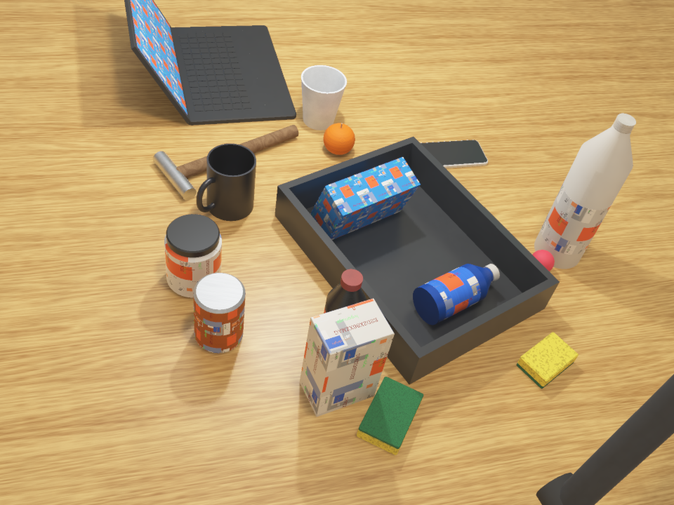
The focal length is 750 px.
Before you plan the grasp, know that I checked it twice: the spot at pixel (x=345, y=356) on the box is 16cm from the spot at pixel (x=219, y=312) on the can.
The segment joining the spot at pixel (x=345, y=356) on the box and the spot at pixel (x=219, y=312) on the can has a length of 16cm.
